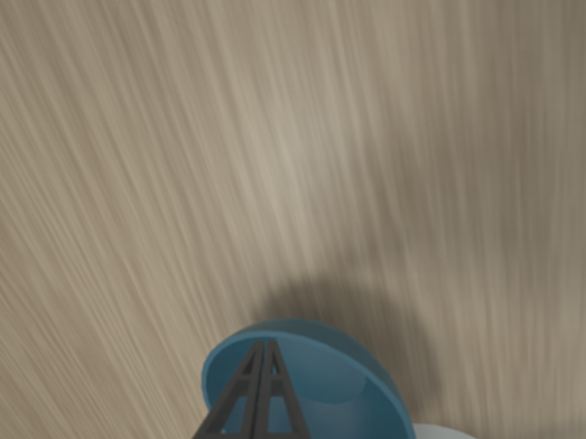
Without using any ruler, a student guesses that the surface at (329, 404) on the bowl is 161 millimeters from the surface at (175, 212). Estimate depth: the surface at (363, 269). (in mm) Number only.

147

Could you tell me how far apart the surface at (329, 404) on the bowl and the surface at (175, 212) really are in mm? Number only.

144

